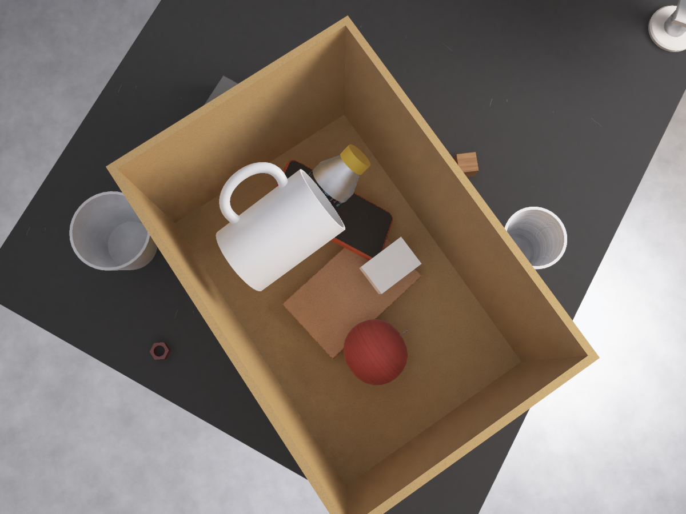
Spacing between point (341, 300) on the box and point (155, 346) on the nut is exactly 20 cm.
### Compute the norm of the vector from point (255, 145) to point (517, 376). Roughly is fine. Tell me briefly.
Between point (255, 145) and point (517, 376), the distance is 34 cm.

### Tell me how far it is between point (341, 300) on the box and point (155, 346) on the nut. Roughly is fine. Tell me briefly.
Point (341, 300) on the box and point (155, 346) on the nut are 20 cm apart.

